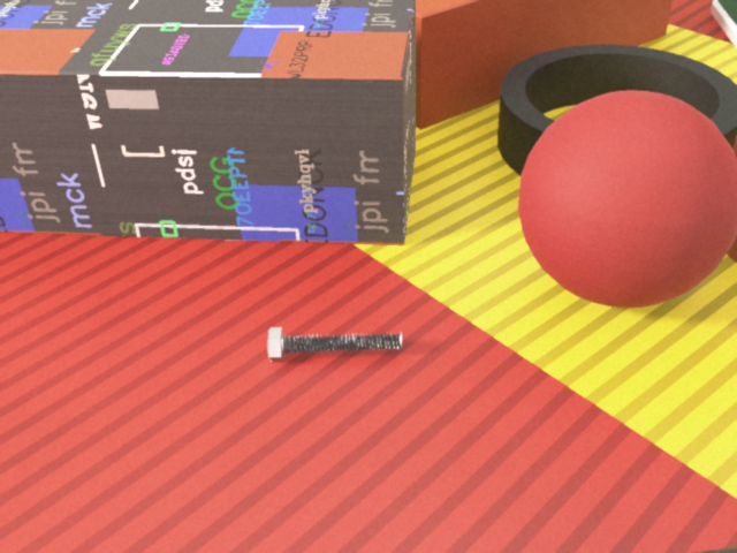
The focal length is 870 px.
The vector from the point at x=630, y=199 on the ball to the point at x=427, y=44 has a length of 149 mm.
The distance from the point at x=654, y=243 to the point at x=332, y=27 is 138 mm.
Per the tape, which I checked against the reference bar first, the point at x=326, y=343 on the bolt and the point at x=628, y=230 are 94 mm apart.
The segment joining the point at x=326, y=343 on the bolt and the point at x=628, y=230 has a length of 94 mm.
